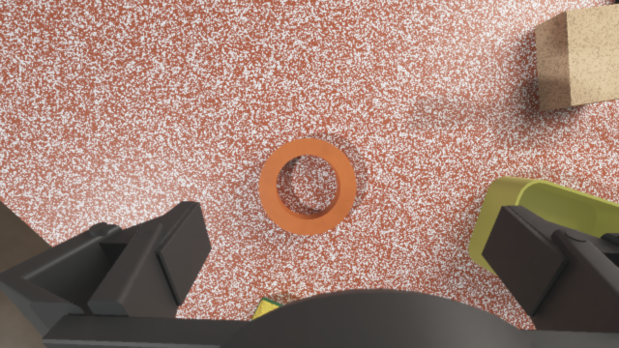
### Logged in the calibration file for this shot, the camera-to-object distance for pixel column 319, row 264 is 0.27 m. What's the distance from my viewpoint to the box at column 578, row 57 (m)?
0.239

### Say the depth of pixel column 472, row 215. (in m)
0.278

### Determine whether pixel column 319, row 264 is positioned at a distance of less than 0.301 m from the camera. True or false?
True

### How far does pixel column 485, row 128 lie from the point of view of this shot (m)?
0.271

